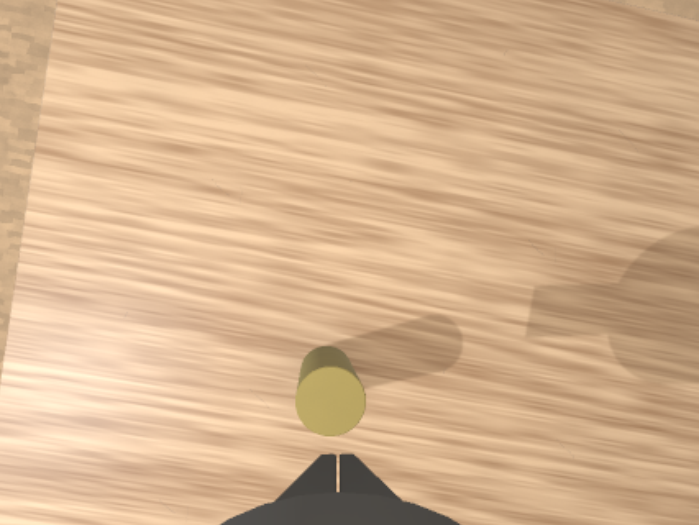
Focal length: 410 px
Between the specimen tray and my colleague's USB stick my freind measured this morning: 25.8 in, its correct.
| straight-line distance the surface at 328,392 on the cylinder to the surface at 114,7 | 10 in |
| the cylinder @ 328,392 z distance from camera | 7 in |
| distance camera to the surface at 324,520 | 2 in |
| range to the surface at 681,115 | 11.1 in |
